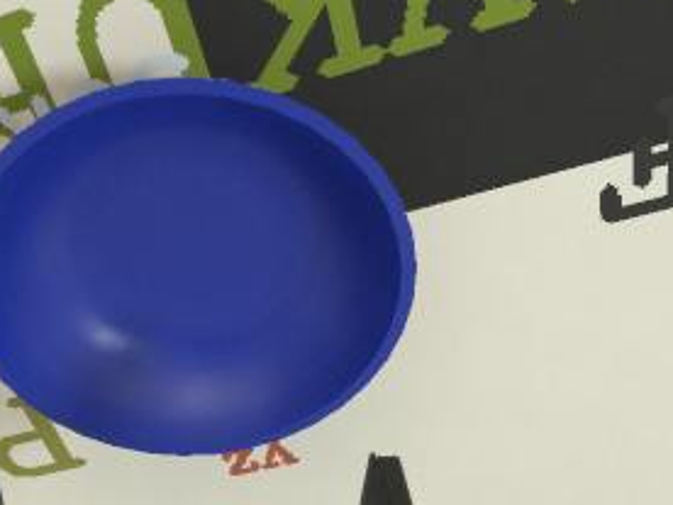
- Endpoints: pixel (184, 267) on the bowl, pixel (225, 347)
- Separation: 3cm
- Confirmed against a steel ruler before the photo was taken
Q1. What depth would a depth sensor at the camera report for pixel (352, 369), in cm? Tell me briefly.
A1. Pixel (352, 369) has a depth from the camera of 23.4cm.

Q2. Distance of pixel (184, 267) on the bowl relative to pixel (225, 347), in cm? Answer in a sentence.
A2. A straight line from pixel (184, 267) on the bowl to pixel (225, 347) would be 3cm long.

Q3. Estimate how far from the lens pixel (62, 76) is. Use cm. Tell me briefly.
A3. Measured from the camera, pixel (62, 76) is 20.5cm away.

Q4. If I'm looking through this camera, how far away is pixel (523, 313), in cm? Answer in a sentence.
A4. Seen from the camera, pixel (523, 313) lies at a depth of 26.8cm.

